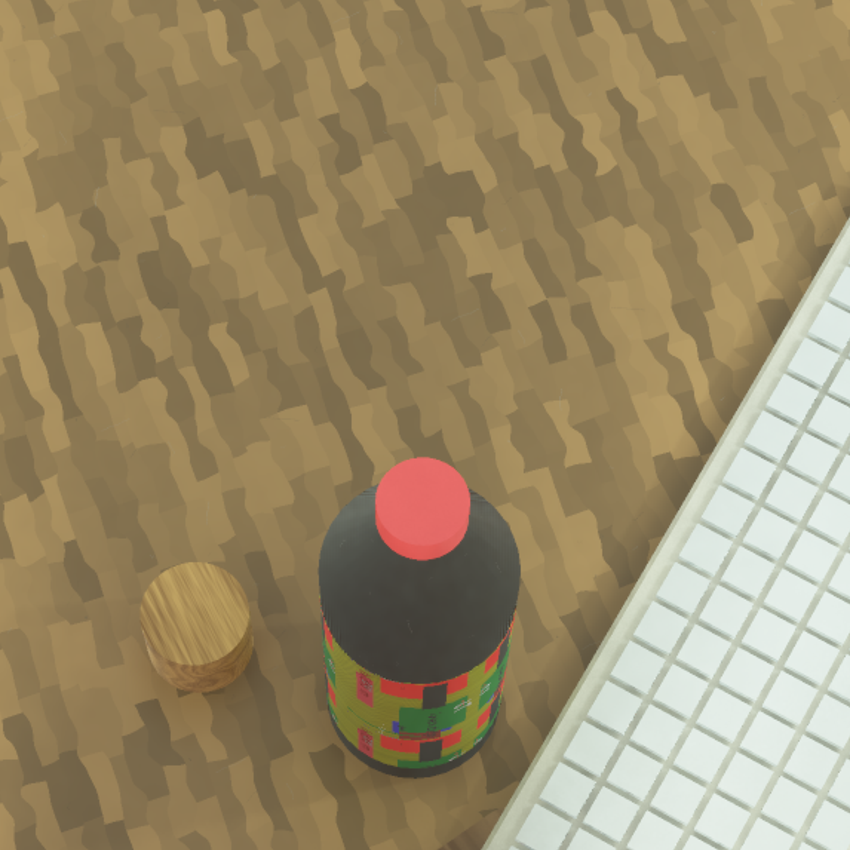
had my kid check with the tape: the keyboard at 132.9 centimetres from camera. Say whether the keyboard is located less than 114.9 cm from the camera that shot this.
No
